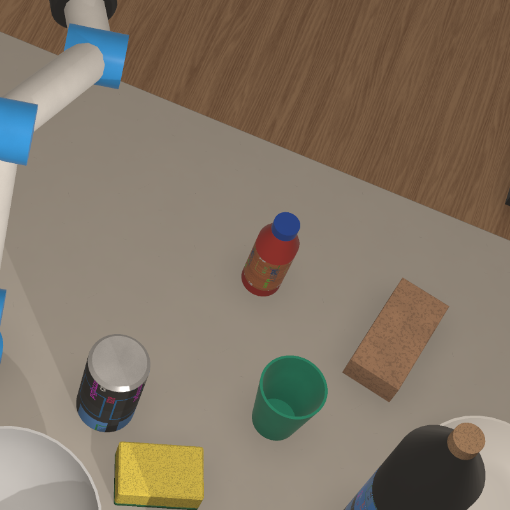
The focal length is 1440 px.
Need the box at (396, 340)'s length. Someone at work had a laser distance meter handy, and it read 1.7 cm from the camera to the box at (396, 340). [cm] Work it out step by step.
1.7 cm can't be right, so I'll go by the picture.
Depth ≈ 166.1 cm
Endpoints: (366, 387), (426, 293)
Size in the image = √((426 - 366)² + (387 - 293)²) = 112 px
Actual size = depth × size in the image / focal length = 166.1 × 112 / 1440 = 12.9 cm
